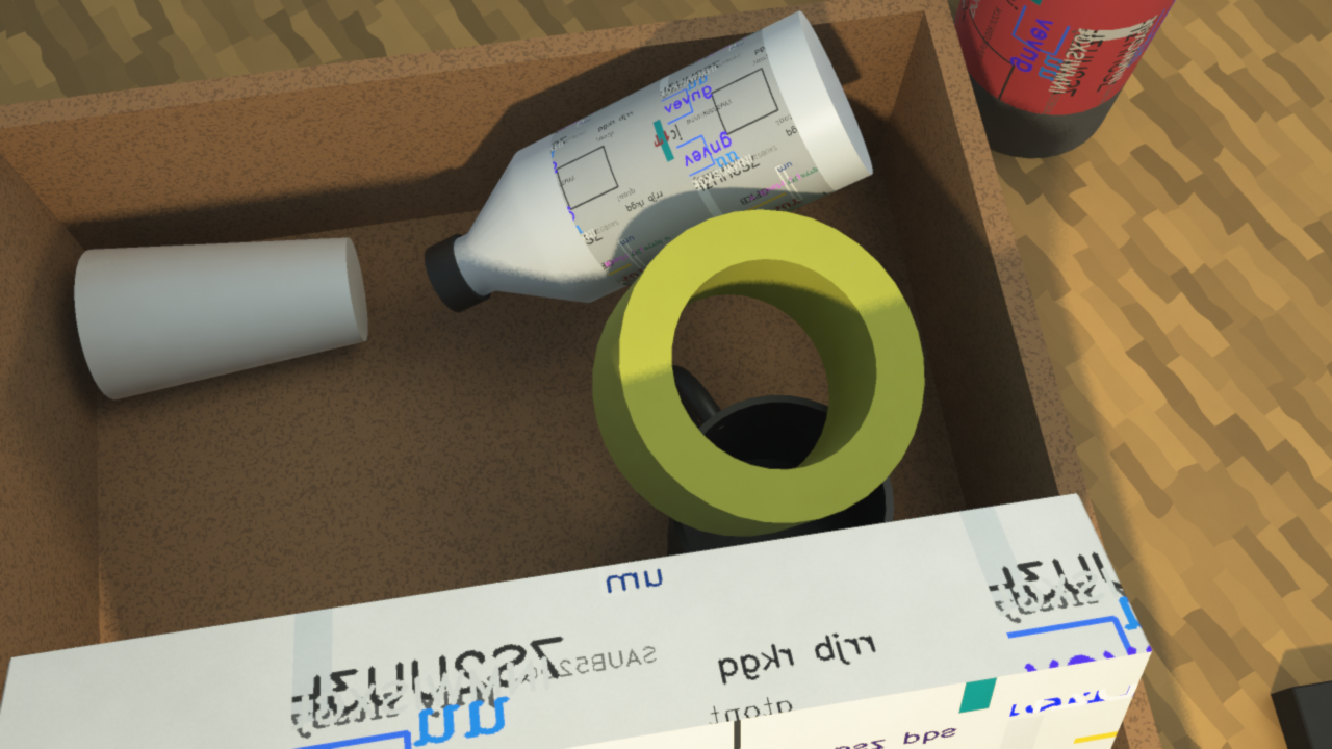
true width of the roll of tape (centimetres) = 12.1
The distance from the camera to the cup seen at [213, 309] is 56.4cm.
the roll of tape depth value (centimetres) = 50.4
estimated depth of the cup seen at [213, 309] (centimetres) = 56.4
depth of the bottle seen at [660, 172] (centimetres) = 49.7
